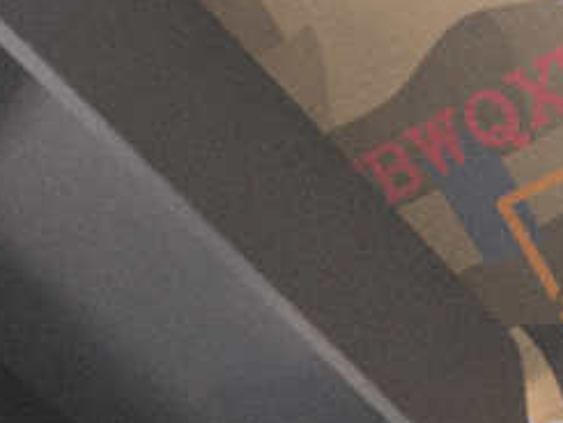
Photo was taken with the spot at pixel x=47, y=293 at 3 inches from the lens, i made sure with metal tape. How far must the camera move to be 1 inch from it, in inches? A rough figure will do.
That comes to 2 inches.

